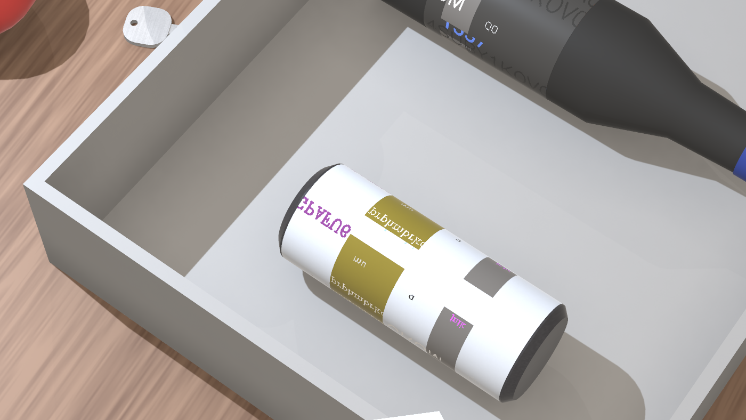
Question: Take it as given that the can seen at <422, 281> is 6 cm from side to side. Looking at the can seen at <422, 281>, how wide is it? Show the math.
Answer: Actual span = 6.0 cm (given)
There's nothing to calculate: the width is 6.0 cm.
